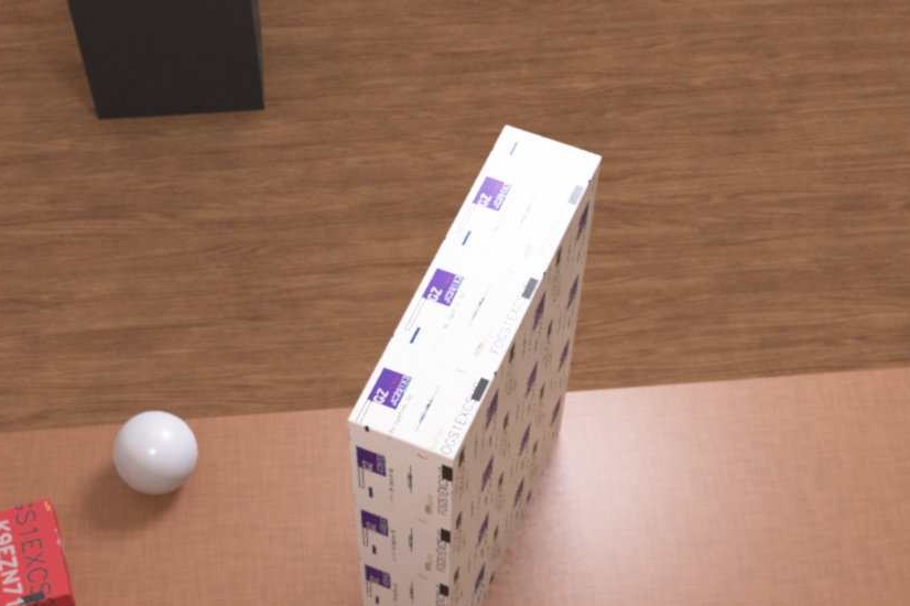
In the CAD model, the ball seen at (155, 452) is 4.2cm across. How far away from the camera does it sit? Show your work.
Real span = 4.2 cm (your figure)
Edges: (126, 482), (184, 423)
Apparent span = sqrt((184 - 126)^2 + (482 - 423)^2) = 83 px
Focal length ≈ 1540 px
Distance from the camera = focal length * real span / apparent span = 1540 * 4.2 / 83 = 77.9 cm
